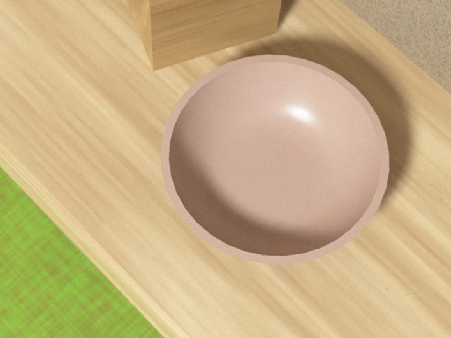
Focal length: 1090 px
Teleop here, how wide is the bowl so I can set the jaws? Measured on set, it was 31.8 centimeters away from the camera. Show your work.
Depth ≈ 31.8 cm (given)
Endpoints: (160, 159), (388, 159)
Apparent size = 388 − 160 = 228 px
Actual size = depth × apparent size / focal length = 31.8 × 228 / 1090 = 6.7 cm
